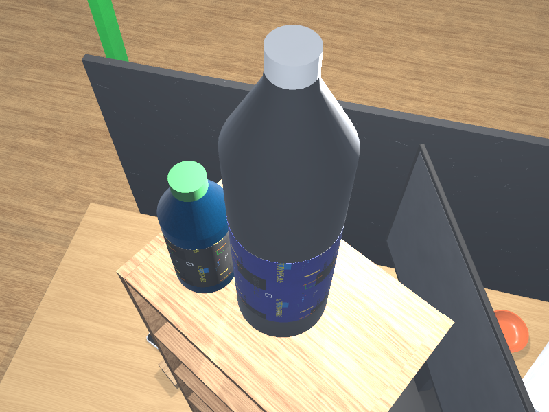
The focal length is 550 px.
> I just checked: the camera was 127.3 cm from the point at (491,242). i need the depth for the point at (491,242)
127.3 cm
